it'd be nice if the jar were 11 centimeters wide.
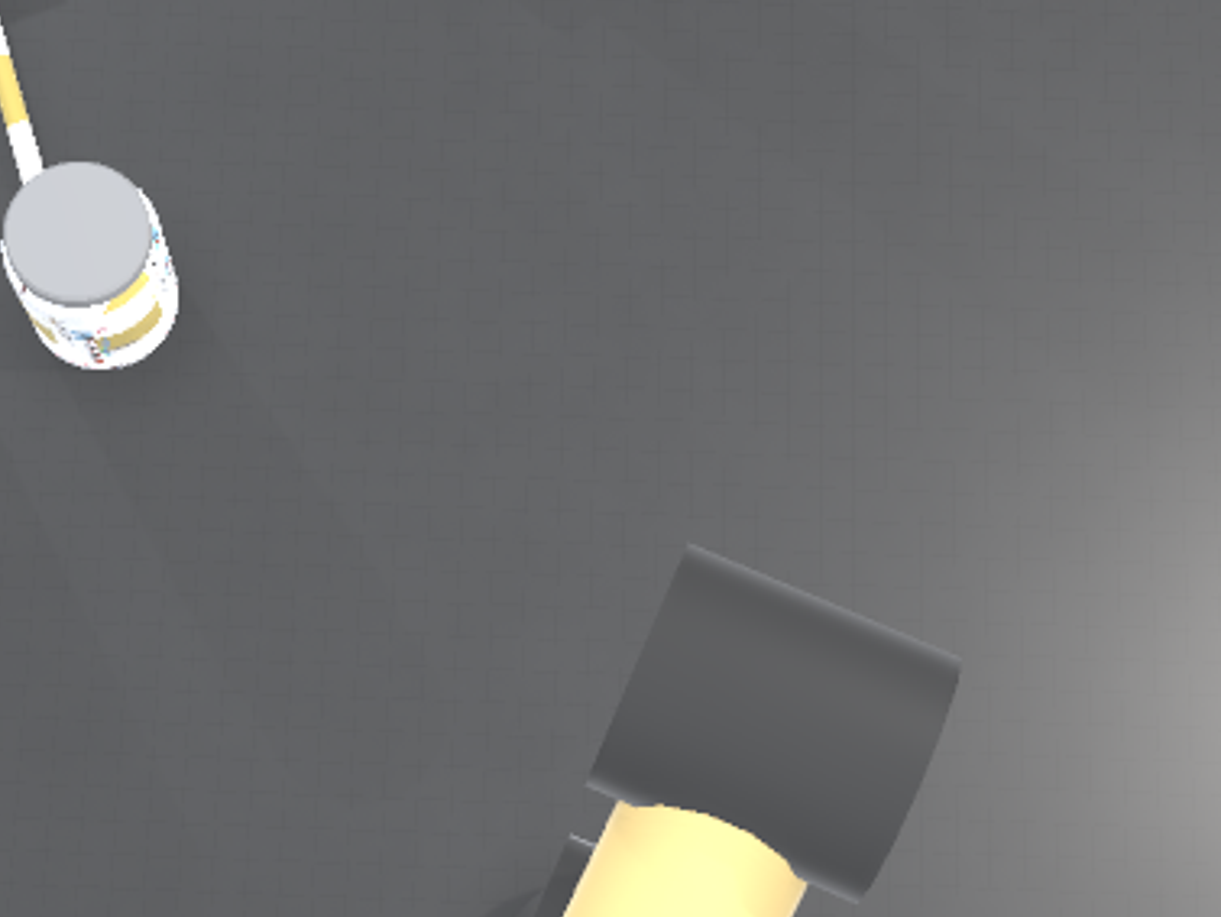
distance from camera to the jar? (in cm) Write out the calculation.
True size ≈ 8.4 cm
Edge pixels: (21, 300), (160, 230)
Size in pixels = √((160 − 21)² + (300 − 230)²) = 156 px
Focal length ≈ 2630 px
Depth = focal length × true size / size in pixels = 2630 × 8.4 / 156 = 141.6 cm
